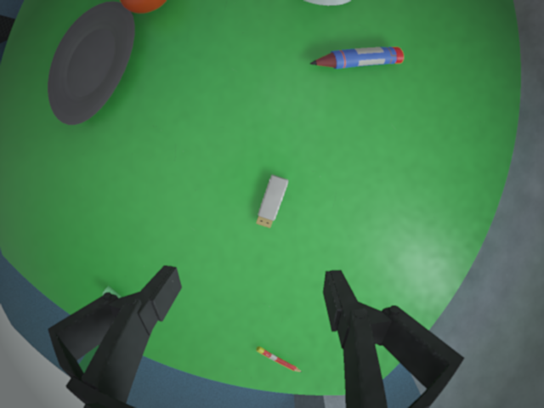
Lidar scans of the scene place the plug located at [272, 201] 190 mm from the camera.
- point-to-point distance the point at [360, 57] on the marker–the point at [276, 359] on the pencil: 356 mm.
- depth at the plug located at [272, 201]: 190 mm.
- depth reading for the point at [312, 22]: 152 mm.
